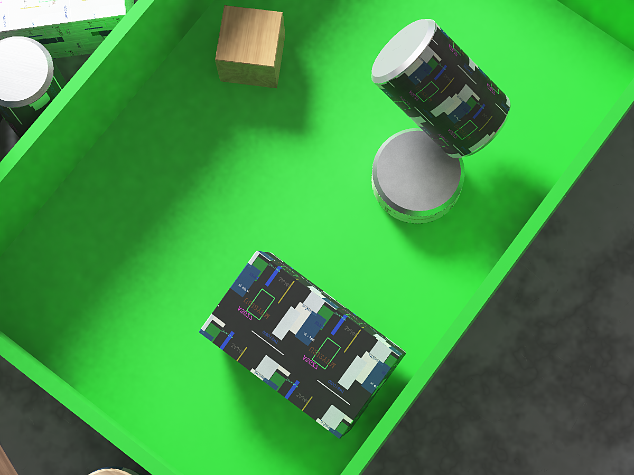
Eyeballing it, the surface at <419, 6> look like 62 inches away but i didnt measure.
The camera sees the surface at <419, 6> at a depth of 47.4 inches.
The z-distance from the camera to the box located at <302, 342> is 41.5 inches.
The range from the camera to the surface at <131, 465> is 43.5 inches.
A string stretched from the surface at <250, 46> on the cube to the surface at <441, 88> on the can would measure 7.7 inches.
